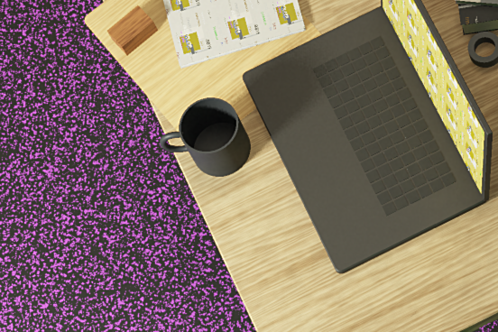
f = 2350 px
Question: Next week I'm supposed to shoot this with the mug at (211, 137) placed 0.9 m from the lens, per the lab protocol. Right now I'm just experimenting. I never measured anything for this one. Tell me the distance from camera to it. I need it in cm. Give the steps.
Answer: True size: about 11.7 cm
Edge pixels: (182, 114), (242, 166)
Size in the image = sqrt((242 - 182)^2 + (166 - 114)^2) = 79 px
Depth = focal length * true size / size in the image = 2350 * 11.7 / 79 = 348.0 cm
